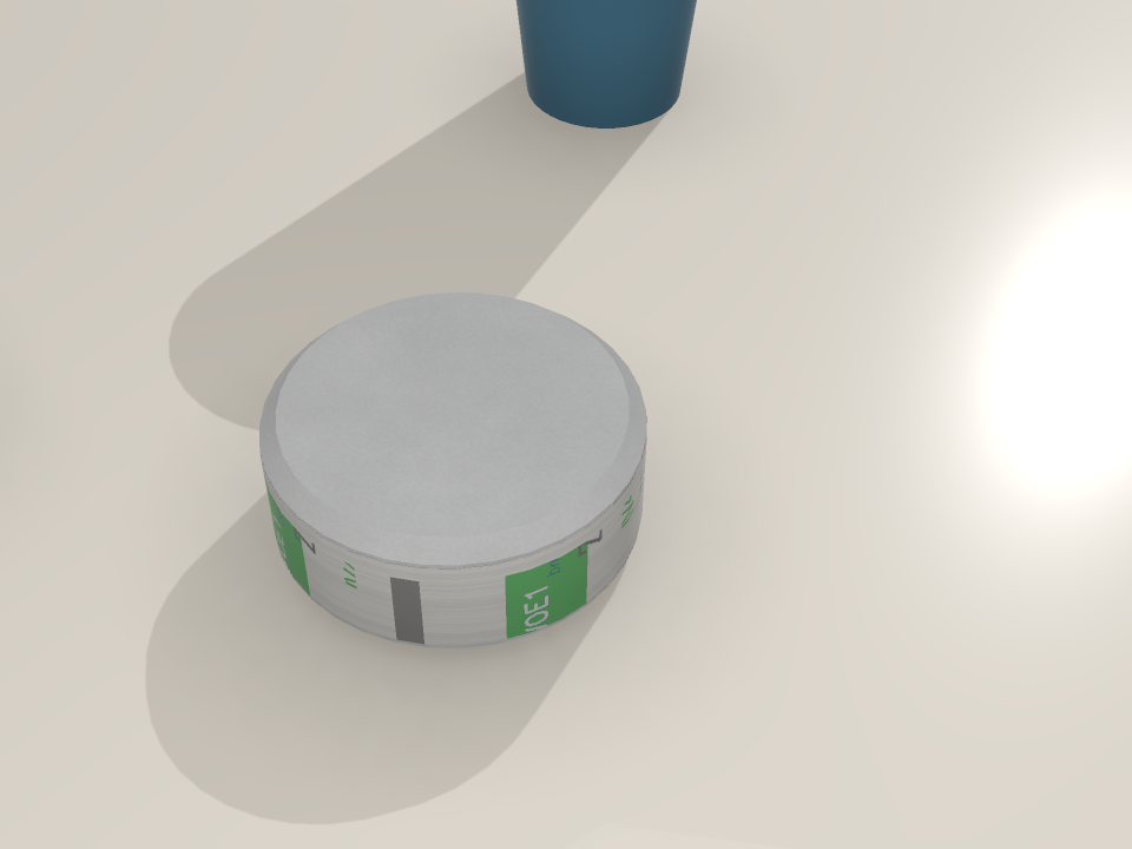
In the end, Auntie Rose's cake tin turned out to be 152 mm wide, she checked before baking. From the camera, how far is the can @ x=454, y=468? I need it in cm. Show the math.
Real size ≈ 8.1 cm
Opposite edges: (263, 470), (644, 470)
Size in pixels = 644 − 263 = 381 px
Focal length ≈ 1570 px
Depth = focal length × real size / size in pixels = 1570 × 8.1 / 381 = 33.4 cm
